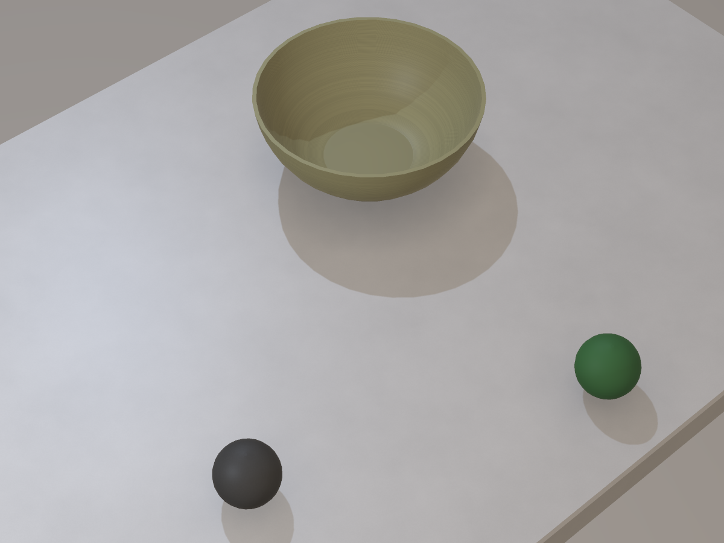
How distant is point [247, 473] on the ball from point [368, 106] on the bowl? 35.9cm
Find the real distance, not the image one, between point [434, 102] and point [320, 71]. 9cm
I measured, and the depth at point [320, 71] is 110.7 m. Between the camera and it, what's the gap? I think there's been a mix-up: it looks like 110.7cm, not 110.7 m.
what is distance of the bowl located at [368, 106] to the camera 111.9cm
